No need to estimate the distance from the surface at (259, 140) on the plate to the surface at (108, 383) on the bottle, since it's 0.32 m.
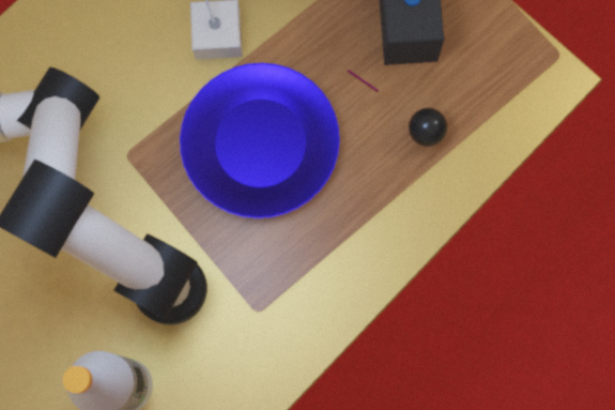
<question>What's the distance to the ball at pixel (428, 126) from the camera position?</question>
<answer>1.11 m</answer>
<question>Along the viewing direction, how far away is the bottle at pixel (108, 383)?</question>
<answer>0.95 m</answer>
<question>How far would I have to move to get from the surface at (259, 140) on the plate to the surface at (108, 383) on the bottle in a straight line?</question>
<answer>0.32 m</answer>
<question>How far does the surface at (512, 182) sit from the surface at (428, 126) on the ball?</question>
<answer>0.59 m</answer>
